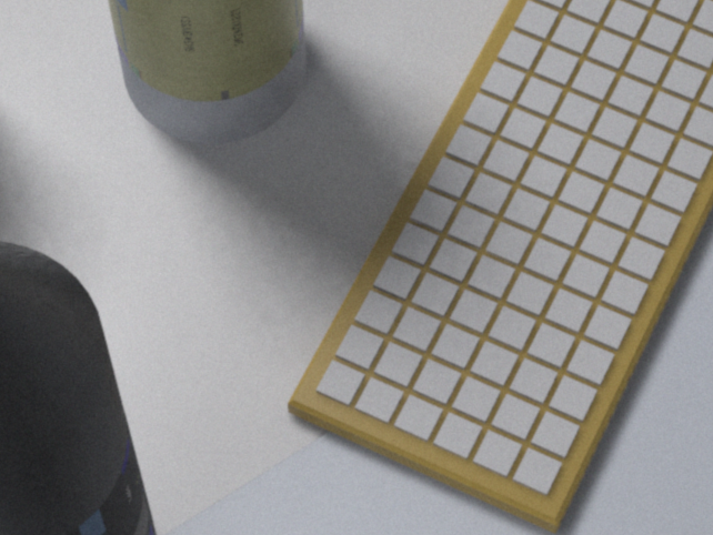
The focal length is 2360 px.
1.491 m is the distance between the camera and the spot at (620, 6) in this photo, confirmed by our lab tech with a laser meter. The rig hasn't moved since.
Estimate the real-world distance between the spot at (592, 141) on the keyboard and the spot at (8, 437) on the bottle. 0.526 m
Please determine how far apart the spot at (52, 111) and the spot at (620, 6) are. 0.365 m
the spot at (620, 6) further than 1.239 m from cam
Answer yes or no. Yes
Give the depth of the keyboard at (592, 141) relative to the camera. 1.448 m
